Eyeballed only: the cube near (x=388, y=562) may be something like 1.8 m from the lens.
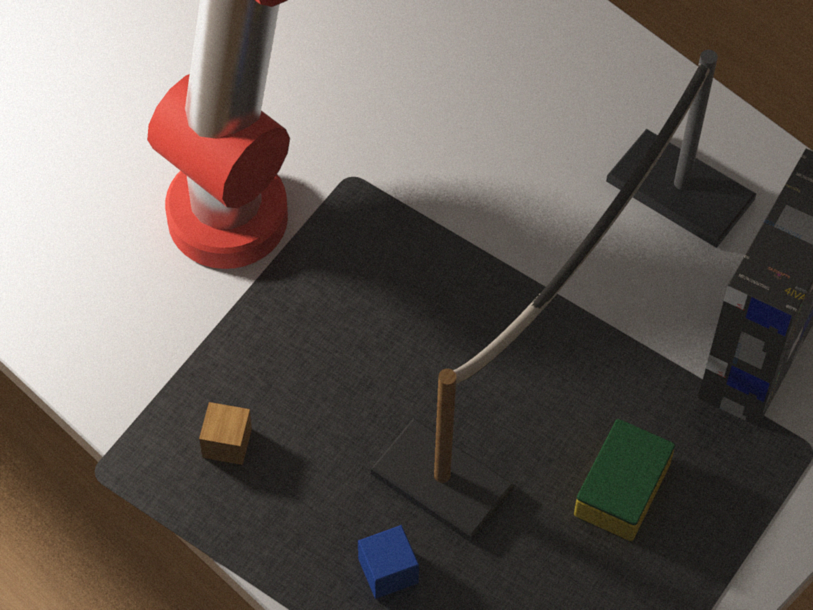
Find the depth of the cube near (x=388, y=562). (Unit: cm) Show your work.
Real size ≈ 4.5 cm
Edge pixels: (364, 570), (413, 552)
Apparent size = sqrt((413 - 364)^2 + (570 - 552)^2) = 52 px
Focal length ≈ 2140 px
Distance = focal length * real size / apparent size = 2140 * 4.5 / 52 = 185.2 cm
